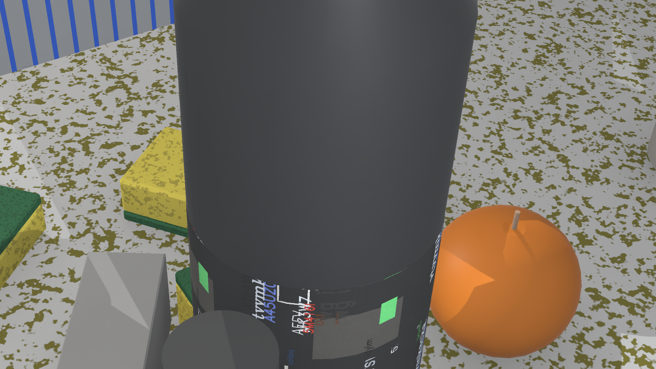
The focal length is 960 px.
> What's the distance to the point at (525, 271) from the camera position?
Somewhere near 434 millimeters.
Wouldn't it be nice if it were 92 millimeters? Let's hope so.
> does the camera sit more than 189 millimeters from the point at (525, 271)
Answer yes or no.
Yes.
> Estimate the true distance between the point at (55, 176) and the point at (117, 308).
Approximately 169 millimeters.
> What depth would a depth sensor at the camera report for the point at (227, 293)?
The depth is 308 millimeters.
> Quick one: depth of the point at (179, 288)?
The camera is 463 millimeters from the point at (179, 288).
